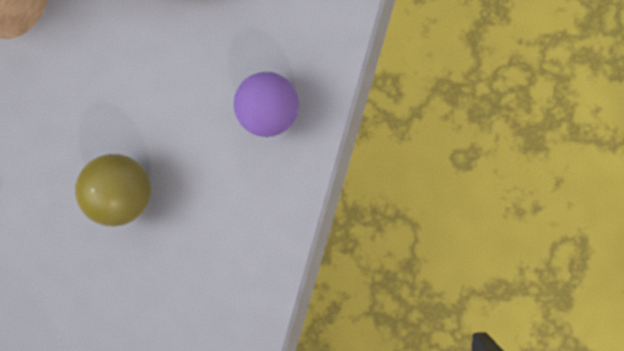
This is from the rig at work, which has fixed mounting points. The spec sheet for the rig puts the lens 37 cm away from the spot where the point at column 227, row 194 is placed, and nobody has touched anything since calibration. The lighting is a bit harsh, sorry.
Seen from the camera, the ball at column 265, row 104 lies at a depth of 33 cm.
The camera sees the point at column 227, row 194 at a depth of 37 cm.
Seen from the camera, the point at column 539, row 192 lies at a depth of 115 cm.
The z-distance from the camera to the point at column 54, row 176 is 40 cm.
